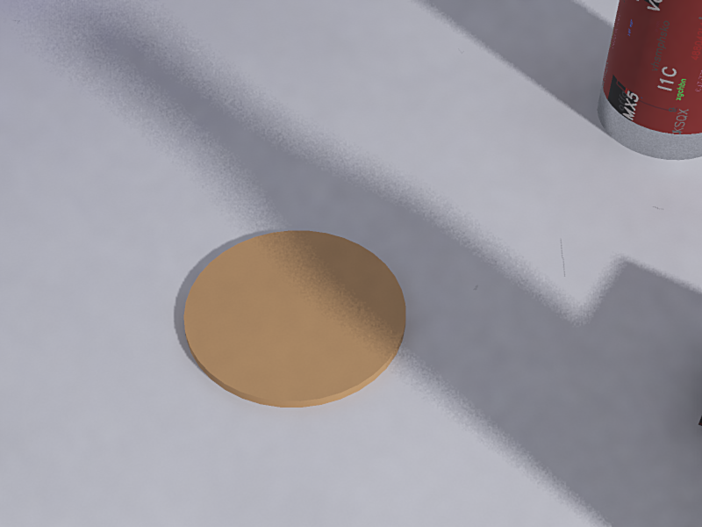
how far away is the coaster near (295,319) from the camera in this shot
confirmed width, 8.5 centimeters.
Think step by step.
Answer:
Real size = 8.5 cm (as stated)
Opposite edges: (184, 318), (405, 318)
Size in the image = 405 - 184 = 221 px
Focal length: about 1150 px
Distance = focal length * real size / size in the image = 1150 * 8.5 / 221 = 44.2 cm
